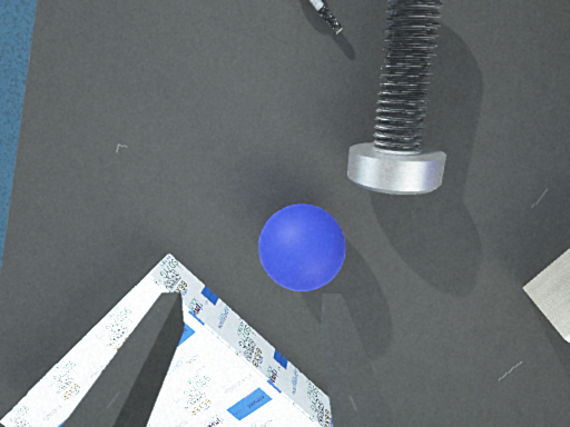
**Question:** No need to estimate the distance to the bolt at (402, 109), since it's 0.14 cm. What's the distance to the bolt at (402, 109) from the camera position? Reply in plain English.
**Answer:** It looks closer to 0.142 m, so I'd double-check that 0.14 cm.

